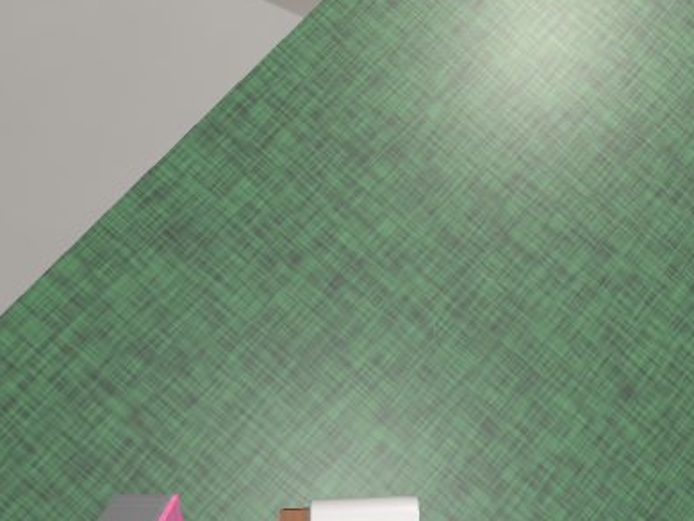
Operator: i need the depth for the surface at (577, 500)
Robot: 290 mm.
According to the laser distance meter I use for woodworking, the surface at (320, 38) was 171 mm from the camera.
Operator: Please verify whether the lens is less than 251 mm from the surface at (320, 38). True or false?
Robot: True.
